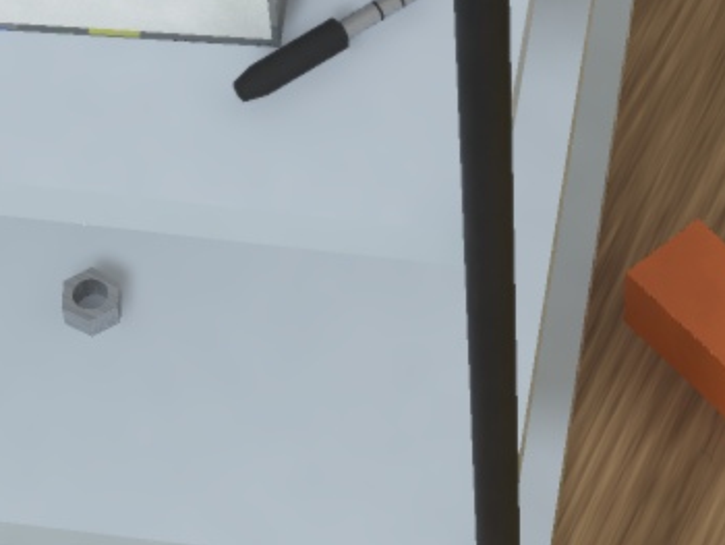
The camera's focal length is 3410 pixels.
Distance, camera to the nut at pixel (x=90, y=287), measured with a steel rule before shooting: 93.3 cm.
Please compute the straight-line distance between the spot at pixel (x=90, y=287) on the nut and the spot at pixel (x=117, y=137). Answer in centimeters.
17.2 cm
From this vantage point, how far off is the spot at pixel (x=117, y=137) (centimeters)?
76.5 cm
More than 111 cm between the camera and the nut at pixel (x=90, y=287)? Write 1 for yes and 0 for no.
0
